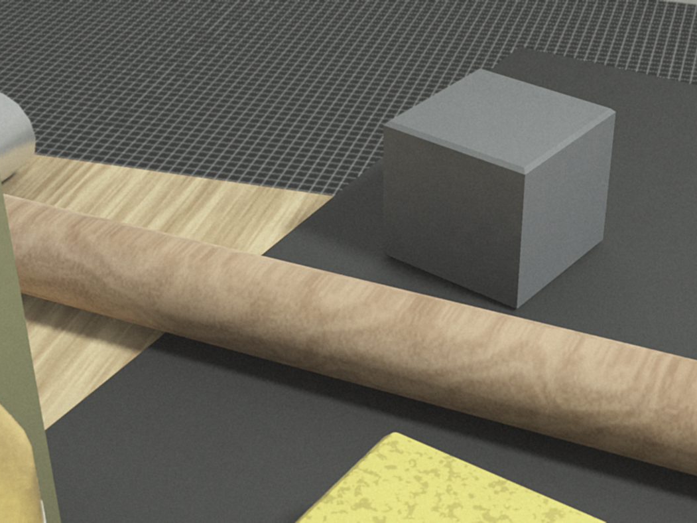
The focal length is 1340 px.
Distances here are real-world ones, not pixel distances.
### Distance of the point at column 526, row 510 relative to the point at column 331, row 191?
~1968 mm.

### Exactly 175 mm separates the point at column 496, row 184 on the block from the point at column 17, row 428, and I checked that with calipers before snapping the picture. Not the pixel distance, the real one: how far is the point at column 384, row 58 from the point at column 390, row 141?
~2303 mm.

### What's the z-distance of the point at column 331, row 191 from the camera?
~2185 mm.

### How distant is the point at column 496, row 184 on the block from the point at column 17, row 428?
175 mm.

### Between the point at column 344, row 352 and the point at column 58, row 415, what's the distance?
~72 mm.

